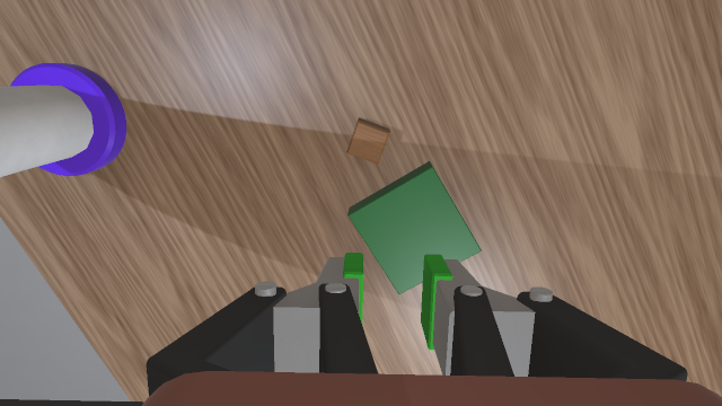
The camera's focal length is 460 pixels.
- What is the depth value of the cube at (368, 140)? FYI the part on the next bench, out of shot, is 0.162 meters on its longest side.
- 0.35 meters
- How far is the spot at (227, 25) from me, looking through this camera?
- 0.357 meters
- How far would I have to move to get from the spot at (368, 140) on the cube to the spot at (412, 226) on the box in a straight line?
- 0.079 meters
